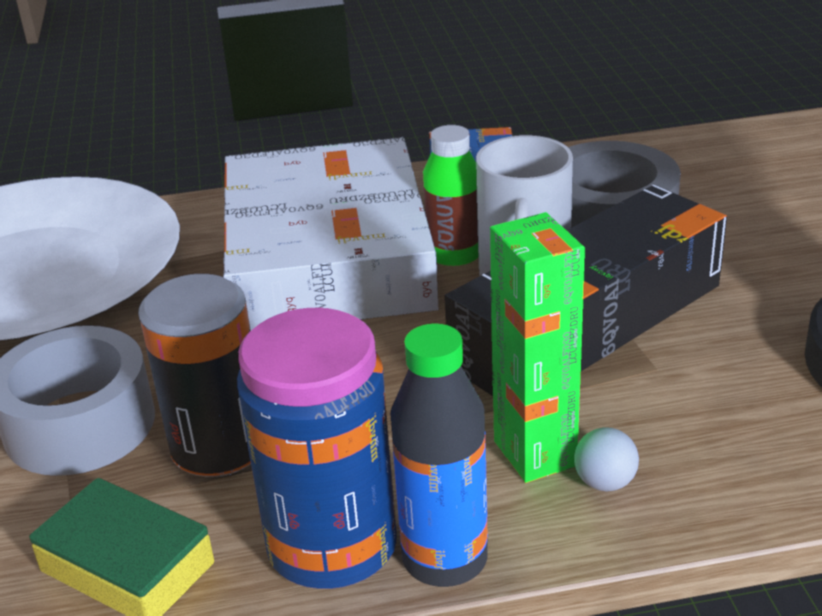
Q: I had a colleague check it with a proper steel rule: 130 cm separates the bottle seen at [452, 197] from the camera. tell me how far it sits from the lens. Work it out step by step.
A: Distance = 130.0 cm (from the question)
So the depth is 130.0 cm.
